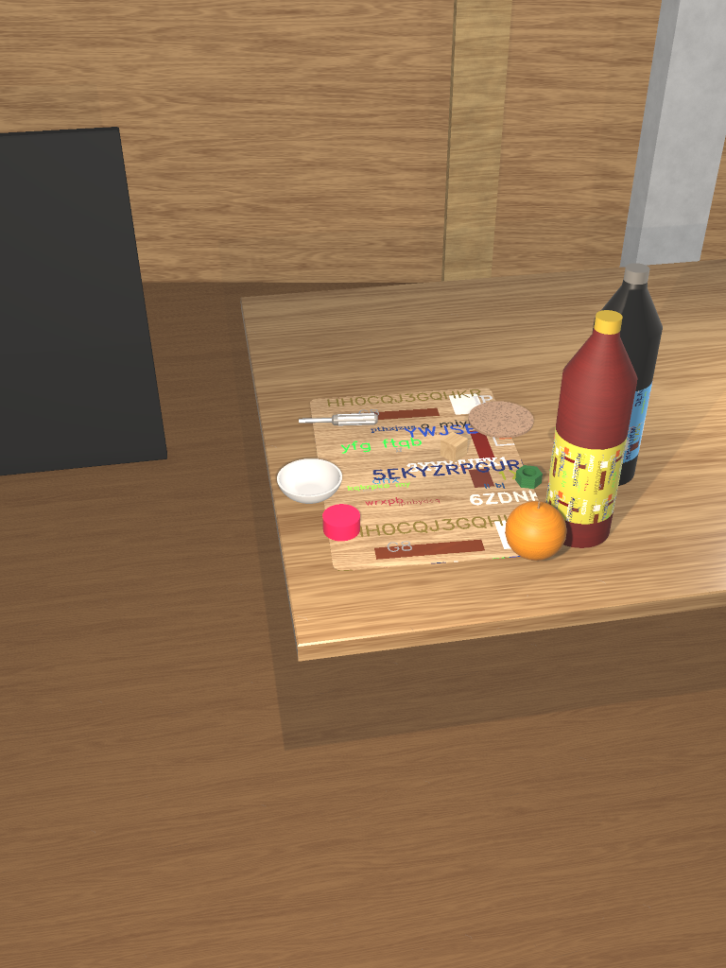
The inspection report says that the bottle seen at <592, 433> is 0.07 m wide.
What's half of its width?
0.035 m
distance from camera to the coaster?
1.253 m
